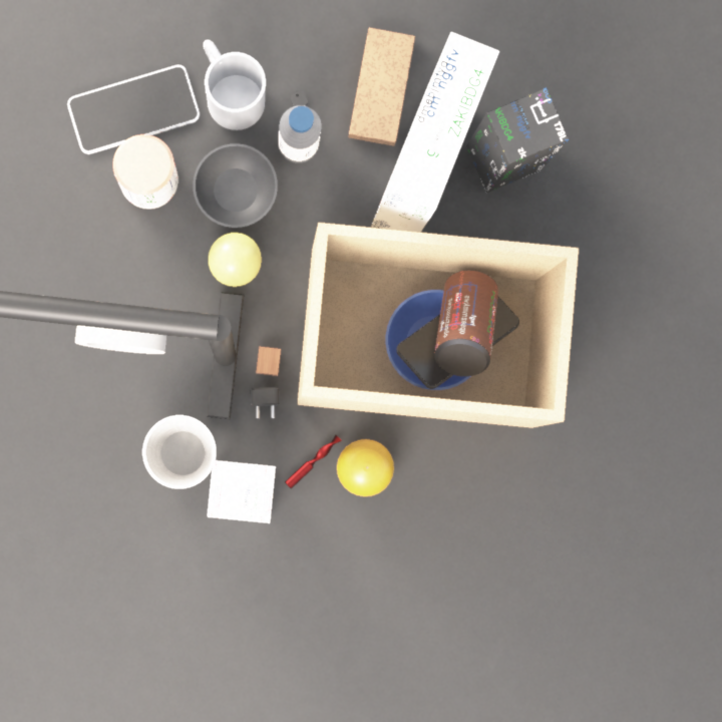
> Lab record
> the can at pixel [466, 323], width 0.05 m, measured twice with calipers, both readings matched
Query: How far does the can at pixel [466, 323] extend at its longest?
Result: Approximately 0.1 m.
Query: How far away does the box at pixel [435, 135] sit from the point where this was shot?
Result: Approximately 1.42 m.
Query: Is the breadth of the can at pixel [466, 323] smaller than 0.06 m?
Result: Yes.
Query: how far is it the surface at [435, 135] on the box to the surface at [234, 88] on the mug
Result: Approximately 0.29 m.
